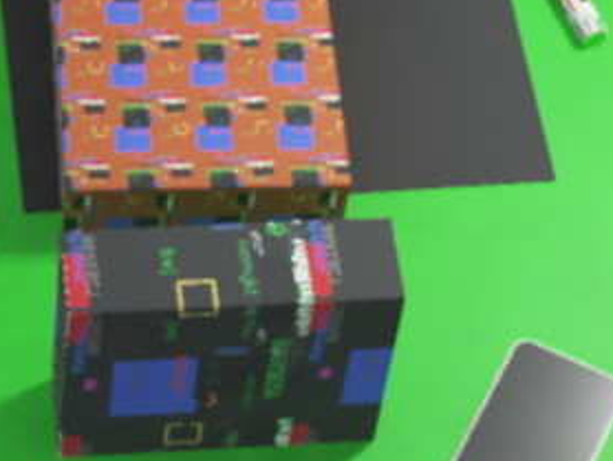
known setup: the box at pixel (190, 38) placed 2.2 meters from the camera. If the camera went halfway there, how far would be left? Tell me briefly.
Going by the figure you gave, it's 1.1 meters.
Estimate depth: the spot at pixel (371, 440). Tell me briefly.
The camera is 2.08 meters from the spot at pixel (371, 440).
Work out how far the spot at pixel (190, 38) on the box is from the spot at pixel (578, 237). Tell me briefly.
I get 0.33 meters.
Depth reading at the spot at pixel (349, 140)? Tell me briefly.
It's 2.23 meters away.
